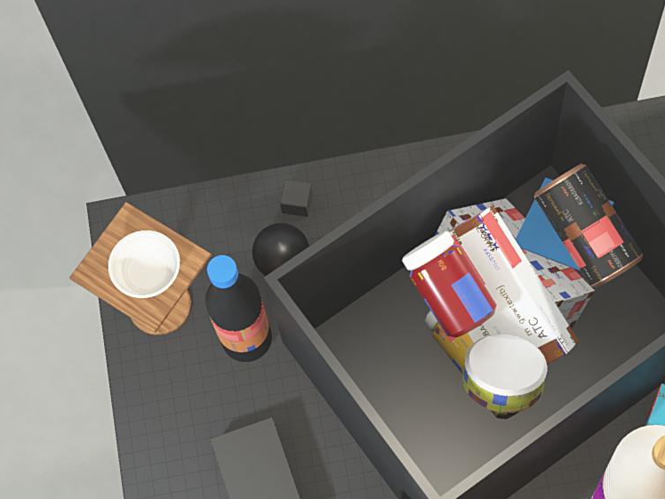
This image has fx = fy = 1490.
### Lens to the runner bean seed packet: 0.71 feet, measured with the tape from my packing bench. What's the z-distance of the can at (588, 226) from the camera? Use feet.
5.2 feet

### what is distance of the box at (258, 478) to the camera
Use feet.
5.4 feet

